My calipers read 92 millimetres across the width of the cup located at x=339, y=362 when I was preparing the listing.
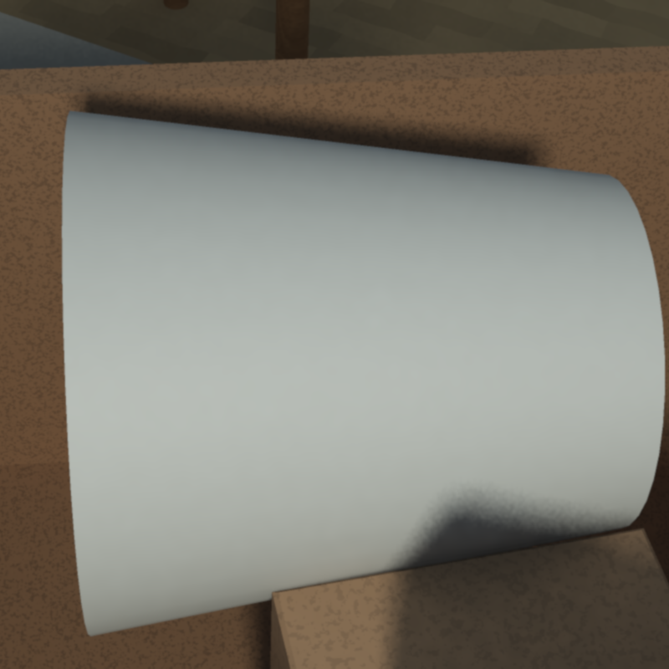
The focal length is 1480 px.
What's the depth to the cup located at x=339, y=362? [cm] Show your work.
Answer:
True size = 9.2 cm (your figure)
Edge pixels: (65, 373), (664, 351)
Size in pixels = sqrt((664 - 65)^2 + (373 - 351)^2) = 599 px
Distance = focal length * true size / size in pixels = 1480 * 9.2 / 599 = 22.7 cm
